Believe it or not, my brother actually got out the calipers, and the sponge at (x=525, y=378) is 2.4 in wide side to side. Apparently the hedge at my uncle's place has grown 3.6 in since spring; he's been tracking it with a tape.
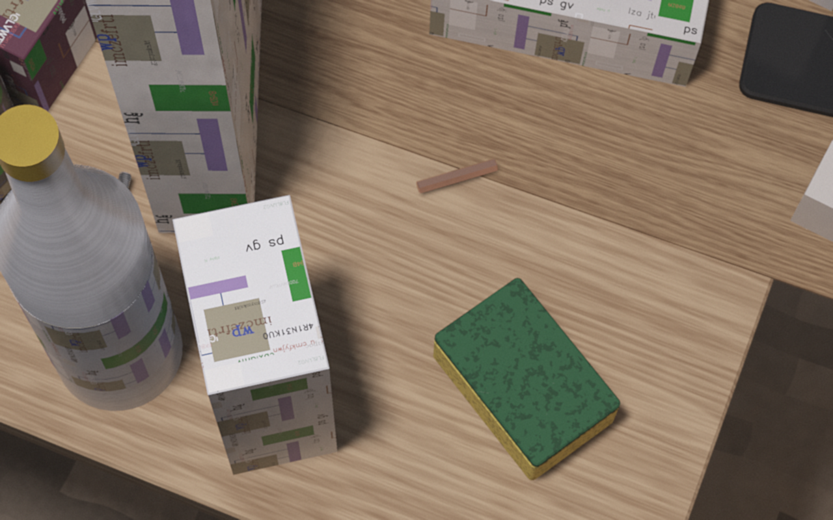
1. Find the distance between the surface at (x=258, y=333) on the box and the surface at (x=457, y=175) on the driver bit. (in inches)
8.4 in.
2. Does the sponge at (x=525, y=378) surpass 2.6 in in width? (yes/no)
No.
